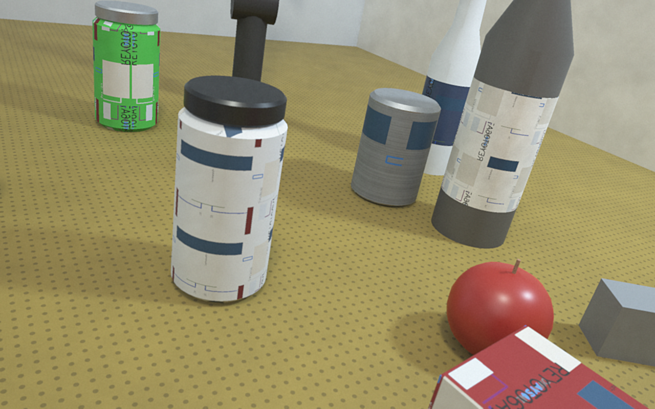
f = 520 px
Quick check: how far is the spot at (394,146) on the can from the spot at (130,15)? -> About 0.313 m
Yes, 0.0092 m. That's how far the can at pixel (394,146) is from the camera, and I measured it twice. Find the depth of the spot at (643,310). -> About 0.358 m
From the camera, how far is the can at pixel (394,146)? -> That 0.0092 m doesn't fit this picture. I'd estimate 0.511 m.
